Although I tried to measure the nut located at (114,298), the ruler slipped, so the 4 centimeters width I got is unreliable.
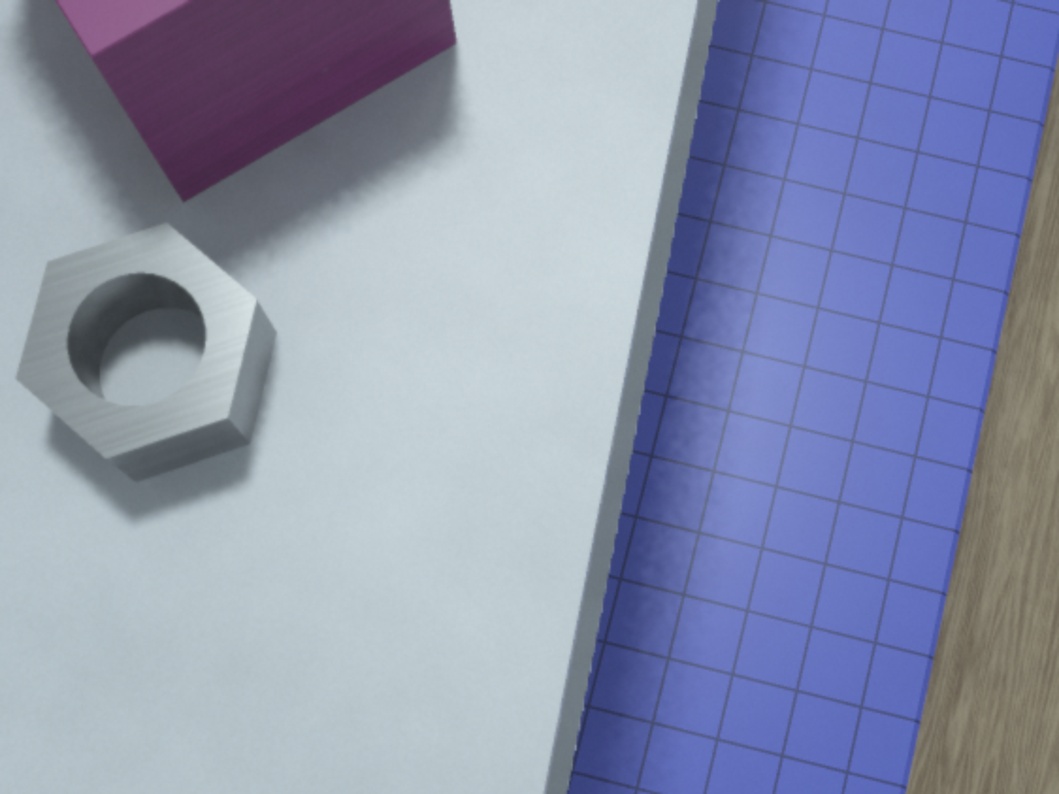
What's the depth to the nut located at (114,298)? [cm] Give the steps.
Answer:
True span ≈ 4.7 cm
Edge pixels: (47, 263), (250, 438)
Span in the image = sqrt((250 - 47)^2 + (438 - 263)^2) = 268 px
Focal length ≈ 1690 px
Depth = focal length * true span / span in the image = 1690 * 4.7 / 268 = 29.6 cm
